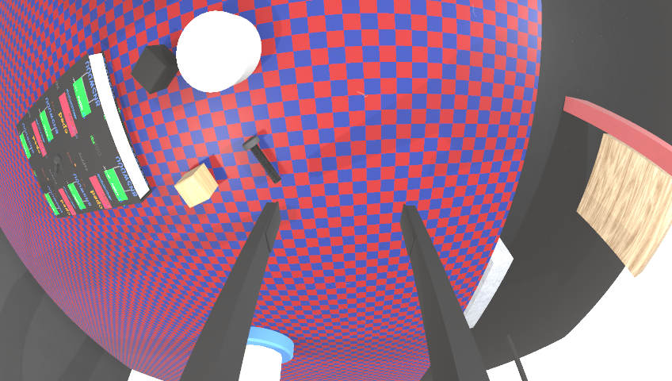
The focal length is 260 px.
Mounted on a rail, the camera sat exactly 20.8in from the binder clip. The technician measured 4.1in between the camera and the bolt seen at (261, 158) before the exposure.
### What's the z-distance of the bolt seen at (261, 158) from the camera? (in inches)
4.1in

